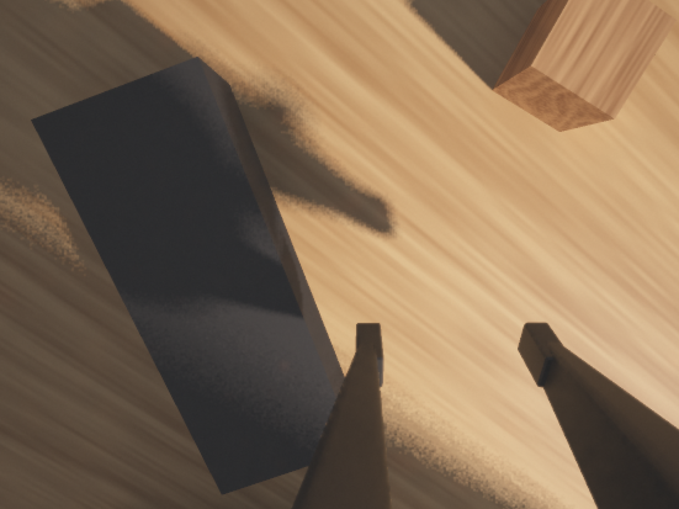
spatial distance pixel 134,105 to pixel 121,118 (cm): 0.5
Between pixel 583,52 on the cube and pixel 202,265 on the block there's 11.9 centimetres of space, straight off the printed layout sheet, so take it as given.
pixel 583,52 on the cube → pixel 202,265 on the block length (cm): 11.9
